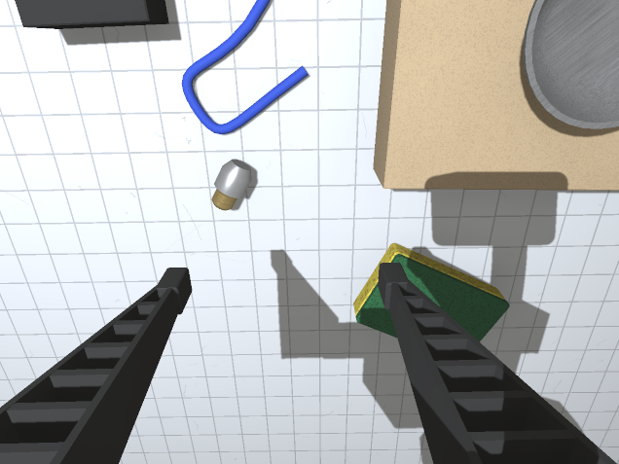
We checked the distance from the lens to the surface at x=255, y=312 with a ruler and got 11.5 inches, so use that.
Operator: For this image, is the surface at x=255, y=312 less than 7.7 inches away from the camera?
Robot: no
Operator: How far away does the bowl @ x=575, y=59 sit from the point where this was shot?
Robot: 7 inches
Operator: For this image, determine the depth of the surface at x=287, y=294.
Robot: 11.2 inches
